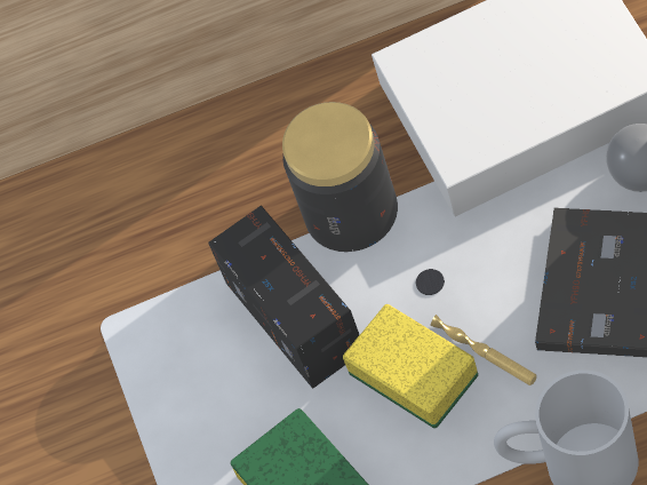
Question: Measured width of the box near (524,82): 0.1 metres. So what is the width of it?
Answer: 0.1 metres

